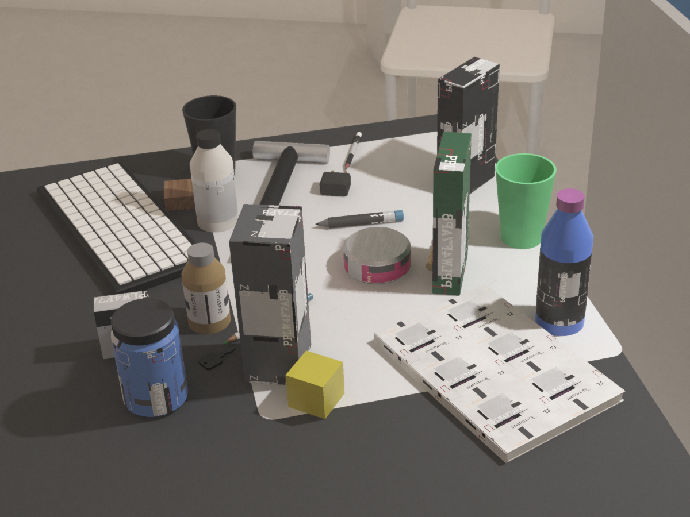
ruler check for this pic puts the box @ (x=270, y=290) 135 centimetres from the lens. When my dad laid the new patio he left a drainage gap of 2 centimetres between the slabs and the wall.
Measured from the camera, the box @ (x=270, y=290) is 135 centimetres away.
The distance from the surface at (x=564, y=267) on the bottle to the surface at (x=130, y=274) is 60 centimetres.
